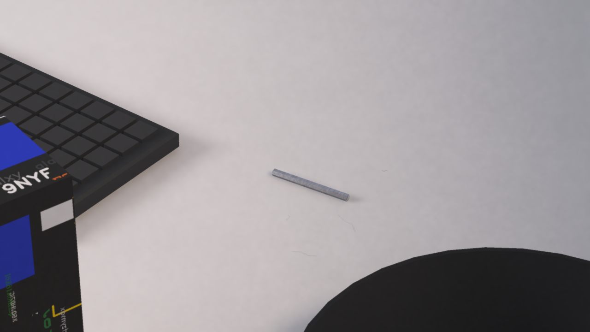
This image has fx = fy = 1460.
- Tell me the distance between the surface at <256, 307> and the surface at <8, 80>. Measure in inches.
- Around 10.9 inches
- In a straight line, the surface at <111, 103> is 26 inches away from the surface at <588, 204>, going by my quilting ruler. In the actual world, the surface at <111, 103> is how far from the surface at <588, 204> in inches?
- 26 inches
